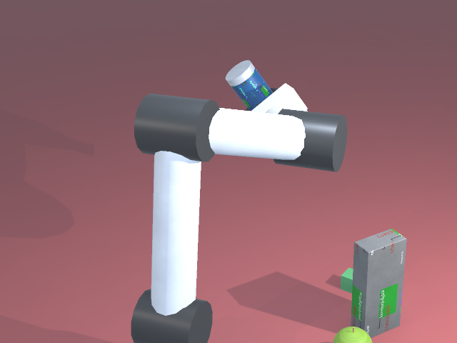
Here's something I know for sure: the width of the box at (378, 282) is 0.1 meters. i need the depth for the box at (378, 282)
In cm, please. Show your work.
Physical span = 10.0 cm (your figure)
Edges: (352, 281), (402, 285)
Span in pixels = √((402 - 352)² + (285 - 281)²) = 50 px
Focal length ≈ 700 px
Depth = focal length · physical span / span in pixels = 700 · 10.0 / 50 = 140.0 cm
